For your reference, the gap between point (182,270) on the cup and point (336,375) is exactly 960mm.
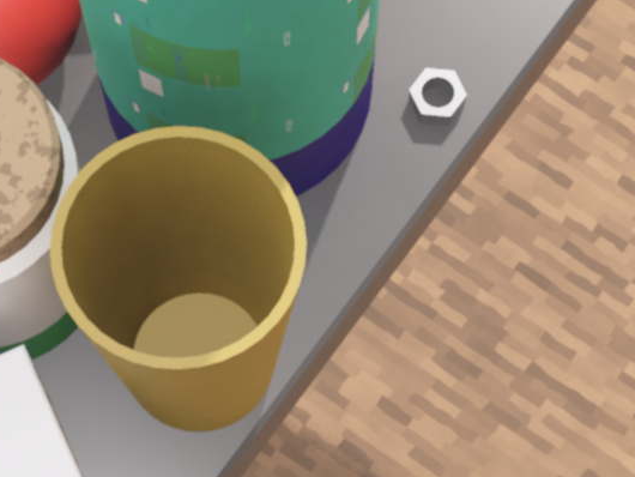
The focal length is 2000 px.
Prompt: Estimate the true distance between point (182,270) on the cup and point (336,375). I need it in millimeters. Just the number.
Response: 960

